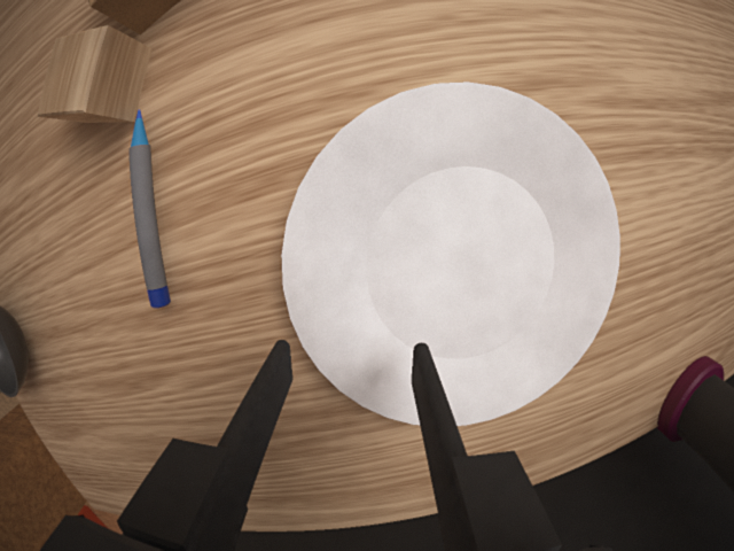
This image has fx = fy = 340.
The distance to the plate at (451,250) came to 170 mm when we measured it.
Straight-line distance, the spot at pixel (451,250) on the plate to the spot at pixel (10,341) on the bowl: 341 mm.
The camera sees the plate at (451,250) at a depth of 170 mm.
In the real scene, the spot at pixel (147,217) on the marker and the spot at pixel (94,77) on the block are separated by 83 mm, point to point.
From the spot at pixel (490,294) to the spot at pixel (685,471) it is 340 mm.
